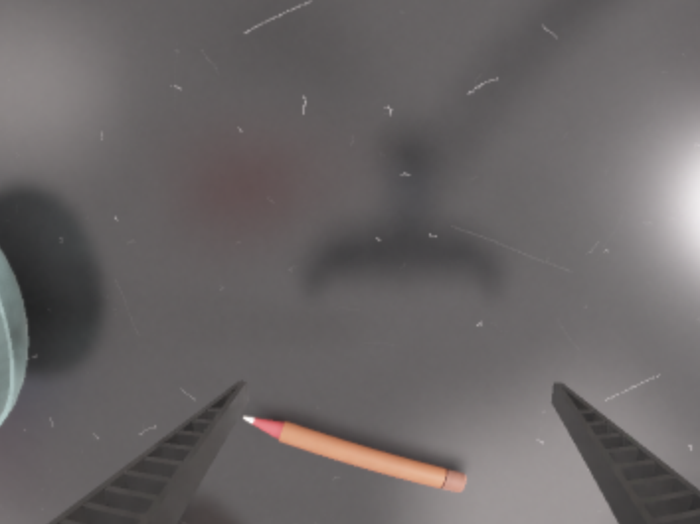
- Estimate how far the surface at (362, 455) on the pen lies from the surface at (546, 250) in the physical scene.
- 13 cm
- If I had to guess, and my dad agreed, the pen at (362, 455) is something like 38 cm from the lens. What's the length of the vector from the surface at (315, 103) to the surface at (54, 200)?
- 14.8 cm
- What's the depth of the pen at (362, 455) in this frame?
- 22.5 cm
